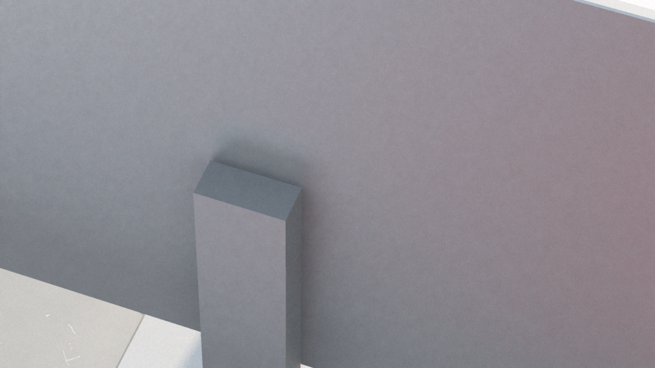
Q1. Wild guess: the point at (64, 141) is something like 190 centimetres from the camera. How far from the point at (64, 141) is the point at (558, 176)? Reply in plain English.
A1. ~30.5 centimetres

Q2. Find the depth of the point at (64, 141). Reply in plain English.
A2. The camera is 128.7 centimetres from the point at (64, 141).

